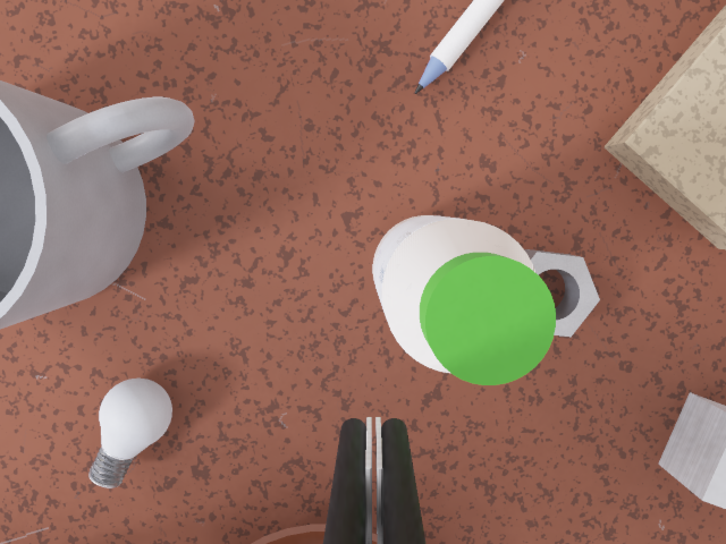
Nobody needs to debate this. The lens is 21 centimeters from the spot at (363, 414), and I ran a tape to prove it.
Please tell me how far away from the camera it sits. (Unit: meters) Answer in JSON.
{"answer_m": 0.21}
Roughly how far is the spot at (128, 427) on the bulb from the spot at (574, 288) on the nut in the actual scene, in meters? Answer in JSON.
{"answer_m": 0.142}
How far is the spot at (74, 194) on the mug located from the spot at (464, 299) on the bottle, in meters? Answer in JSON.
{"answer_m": 0.096}
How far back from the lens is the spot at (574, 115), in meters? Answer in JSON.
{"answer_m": 0.201}
